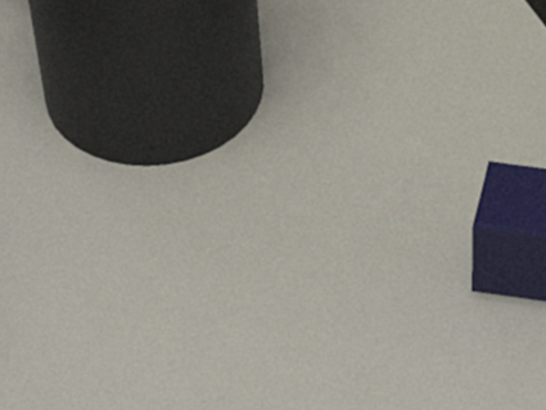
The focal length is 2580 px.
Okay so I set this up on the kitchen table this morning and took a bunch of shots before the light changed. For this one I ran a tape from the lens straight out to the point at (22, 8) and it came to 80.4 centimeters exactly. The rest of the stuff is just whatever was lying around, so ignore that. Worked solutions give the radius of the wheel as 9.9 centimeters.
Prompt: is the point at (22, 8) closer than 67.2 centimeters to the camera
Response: No.

